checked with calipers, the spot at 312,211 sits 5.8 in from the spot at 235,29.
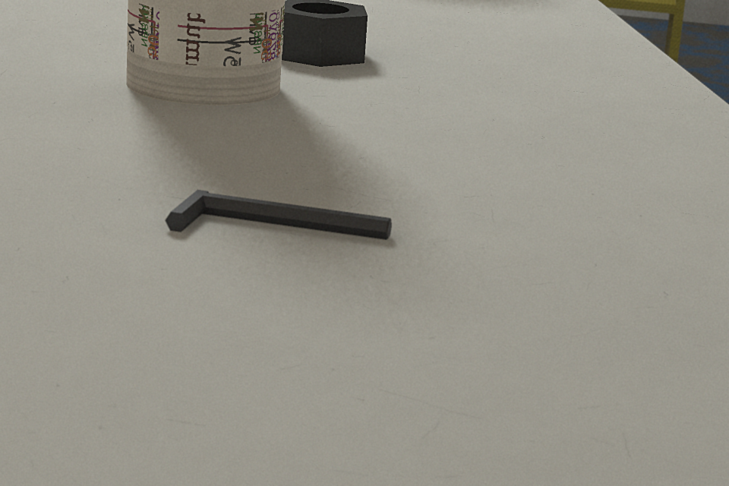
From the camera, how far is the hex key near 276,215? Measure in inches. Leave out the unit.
19.8
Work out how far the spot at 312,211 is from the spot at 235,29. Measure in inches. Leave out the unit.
5.8
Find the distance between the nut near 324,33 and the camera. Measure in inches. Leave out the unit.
27.6
